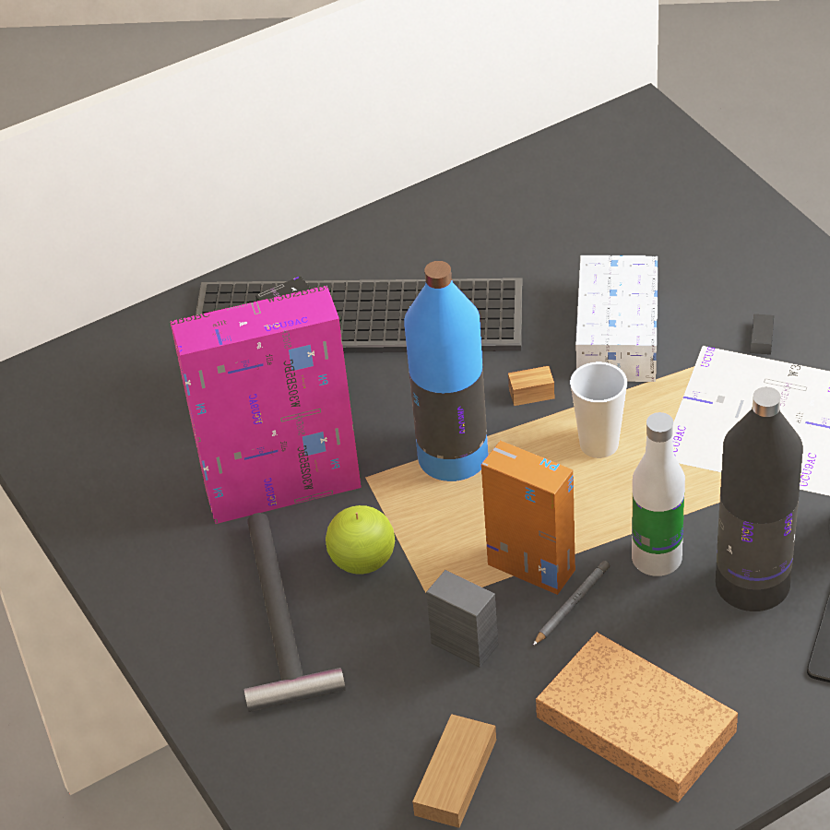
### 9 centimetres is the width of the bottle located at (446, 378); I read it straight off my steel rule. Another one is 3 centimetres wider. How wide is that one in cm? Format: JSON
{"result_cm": 12}

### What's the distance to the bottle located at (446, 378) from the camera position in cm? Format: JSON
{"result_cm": 251}

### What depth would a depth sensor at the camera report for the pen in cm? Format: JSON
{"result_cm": 249}

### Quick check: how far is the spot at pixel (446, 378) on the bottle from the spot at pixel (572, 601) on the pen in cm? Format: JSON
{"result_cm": 31}

